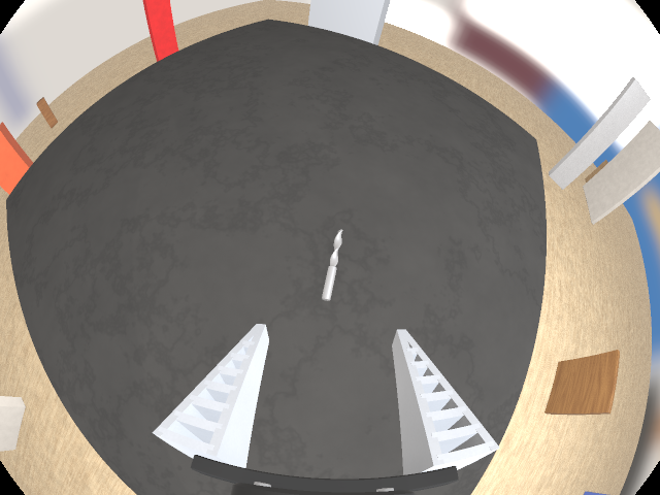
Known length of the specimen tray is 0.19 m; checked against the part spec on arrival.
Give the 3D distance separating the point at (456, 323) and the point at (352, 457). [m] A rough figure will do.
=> 0.17
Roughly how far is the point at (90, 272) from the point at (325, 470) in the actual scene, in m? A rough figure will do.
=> 0.32
